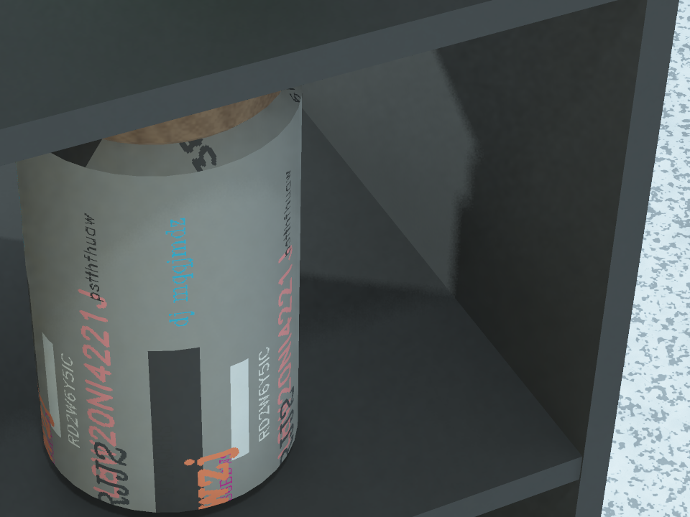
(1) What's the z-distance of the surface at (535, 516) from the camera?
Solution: 57.9 cm.
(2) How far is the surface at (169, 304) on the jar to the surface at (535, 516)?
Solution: 15.5 cm.
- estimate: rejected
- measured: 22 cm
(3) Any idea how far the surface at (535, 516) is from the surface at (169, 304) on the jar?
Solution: 22 cm.
